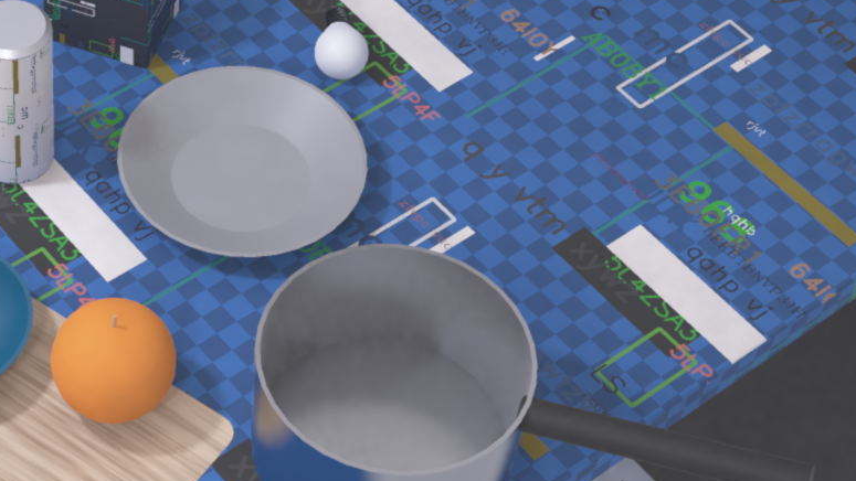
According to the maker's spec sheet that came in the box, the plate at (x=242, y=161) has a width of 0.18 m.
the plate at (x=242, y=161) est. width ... 0.18 m
